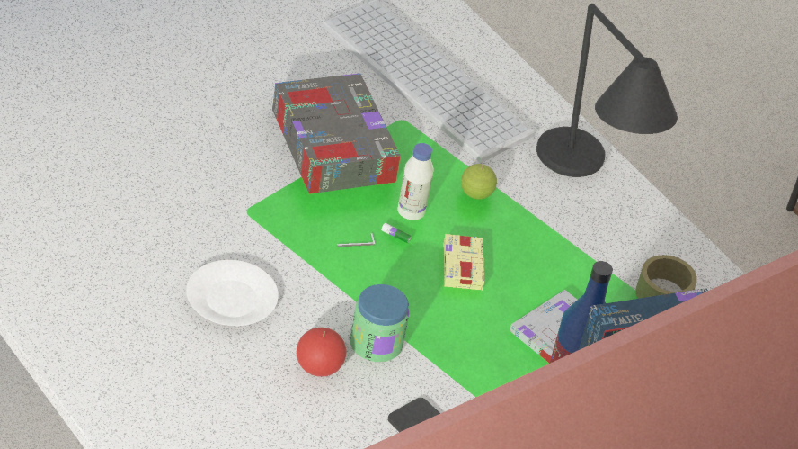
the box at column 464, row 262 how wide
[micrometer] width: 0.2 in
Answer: 0.2 in can't be right. It looks like about 0.2 ft.
